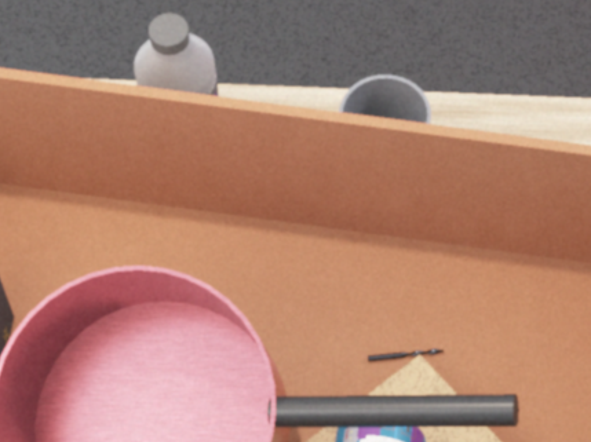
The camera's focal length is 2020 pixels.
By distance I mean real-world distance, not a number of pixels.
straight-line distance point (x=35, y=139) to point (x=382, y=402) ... 0.39 m
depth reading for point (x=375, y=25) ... 2.72 m
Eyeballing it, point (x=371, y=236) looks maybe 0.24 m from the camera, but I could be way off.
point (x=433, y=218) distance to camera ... 1.59 m
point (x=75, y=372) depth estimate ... 1.52 m
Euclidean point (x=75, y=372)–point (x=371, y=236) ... 0.27 m
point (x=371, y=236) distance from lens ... 1.63 m
